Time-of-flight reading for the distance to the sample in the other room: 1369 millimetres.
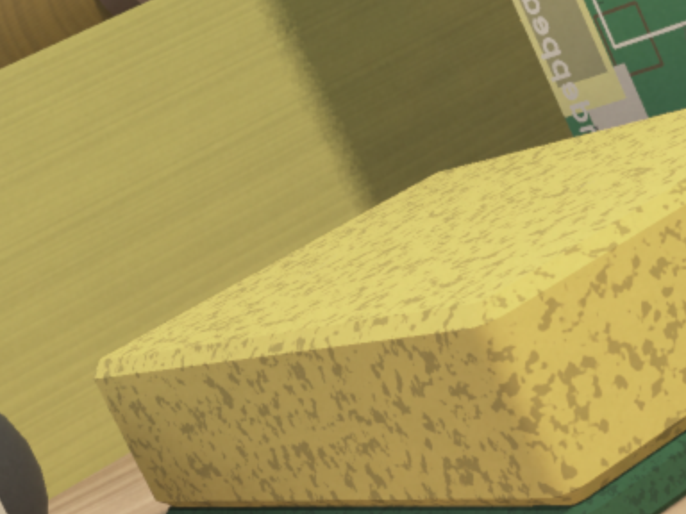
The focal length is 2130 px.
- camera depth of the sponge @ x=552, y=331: 224 millimetres.
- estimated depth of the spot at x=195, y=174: 422 millimetres.
